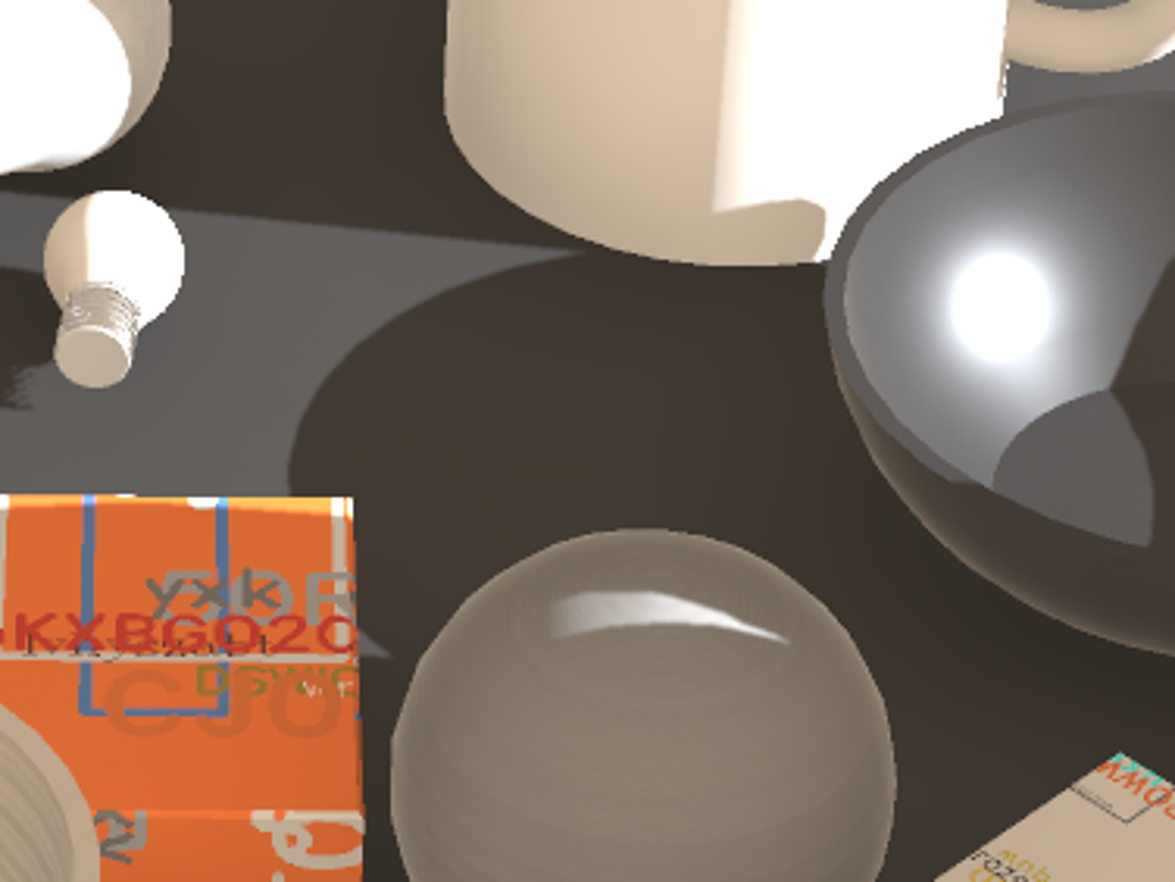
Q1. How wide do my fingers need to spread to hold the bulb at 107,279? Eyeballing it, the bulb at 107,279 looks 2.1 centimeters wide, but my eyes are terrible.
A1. 2 centimeters

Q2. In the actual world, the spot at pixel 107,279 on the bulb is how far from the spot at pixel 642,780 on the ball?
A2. 17.9 centimeters

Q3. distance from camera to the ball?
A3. 72.7 centimeters

